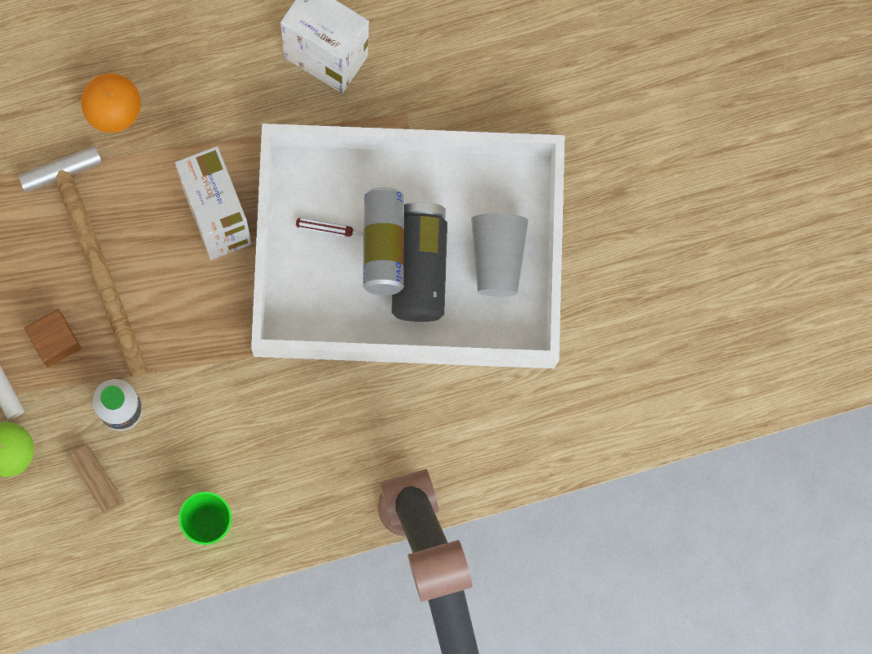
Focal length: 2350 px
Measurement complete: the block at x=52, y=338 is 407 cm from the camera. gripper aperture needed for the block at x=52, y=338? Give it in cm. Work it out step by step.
Distance from the camera ≈ 407.0 cm, as given
Opposite edges: (35, 347), (69, 328)
Apparent span = sqrt((69 - 35)^2 + (347 - 328)^2) = 39 px
Physical span = distance from the camera * apparent span / focal length = 407.0 * 39 / 2350 = 6.8 cm
